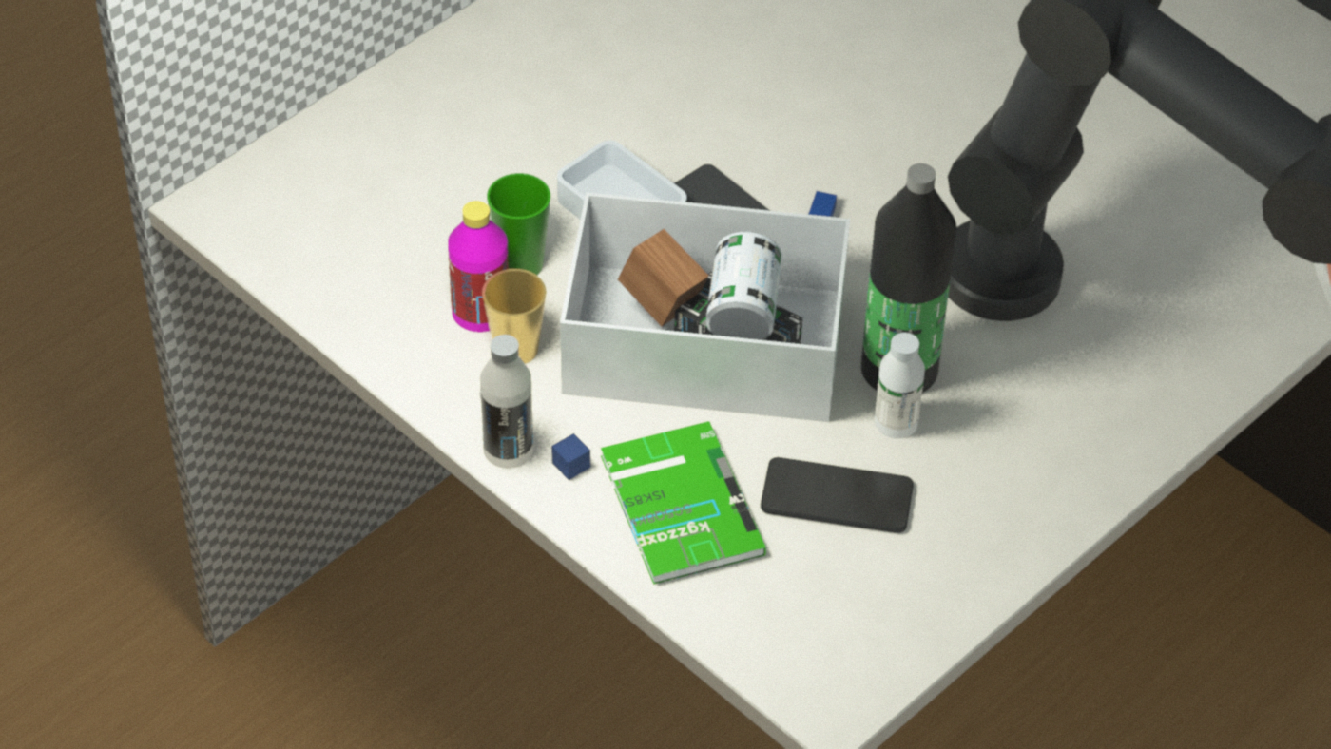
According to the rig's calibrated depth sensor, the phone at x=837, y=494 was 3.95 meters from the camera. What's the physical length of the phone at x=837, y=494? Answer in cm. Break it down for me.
Depth ≈ 395.0 cm (as stated)
Opposite edges: (765, 484), (910, 505)
Apparent size = sqrt((910 - 765)^2 + (505 - 484)^2) = 147 px
Focal length ≈ 2980 px
Physical size = depth * apparent size / focal length = 395.0 * 147 / 2980 = 19.5 cm
